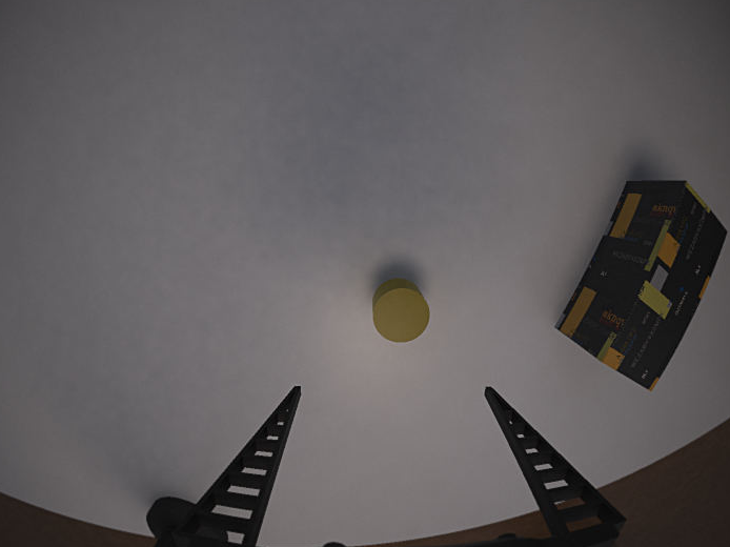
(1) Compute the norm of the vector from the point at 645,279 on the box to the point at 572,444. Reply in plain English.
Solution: I get 0.181 m.
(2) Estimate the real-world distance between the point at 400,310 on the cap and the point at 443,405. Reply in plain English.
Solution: I get 0.097 m.
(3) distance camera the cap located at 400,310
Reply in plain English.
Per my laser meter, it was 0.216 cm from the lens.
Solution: About 0.216 m, going by the photo. Is 0.216 cm a typo?
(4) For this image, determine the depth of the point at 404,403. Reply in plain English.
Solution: 0.26 m from the camera.
